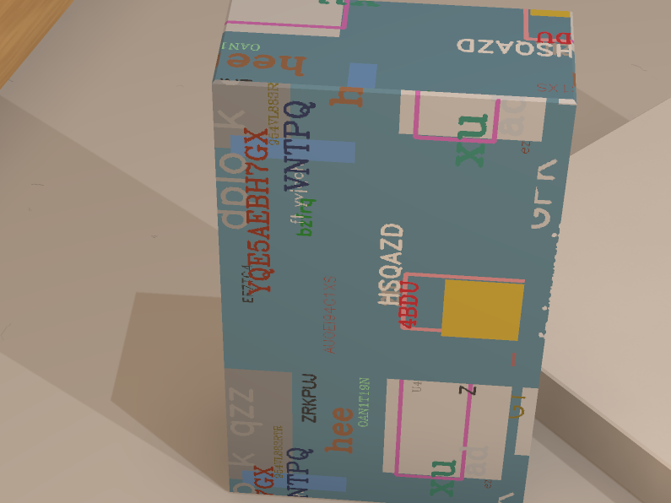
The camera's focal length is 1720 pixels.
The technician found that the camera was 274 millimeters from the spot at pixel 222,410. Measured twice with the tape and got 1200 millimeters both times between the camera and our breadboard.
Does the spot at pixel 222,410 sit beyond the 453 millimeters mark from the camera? No
